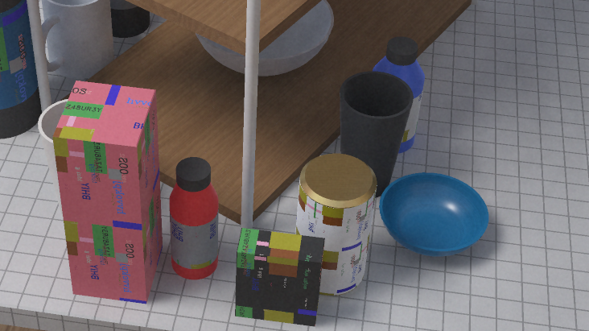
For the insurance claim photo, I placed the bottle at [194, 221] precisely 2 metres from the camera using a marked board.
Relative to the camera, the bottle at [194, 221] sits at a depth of 2 metres.
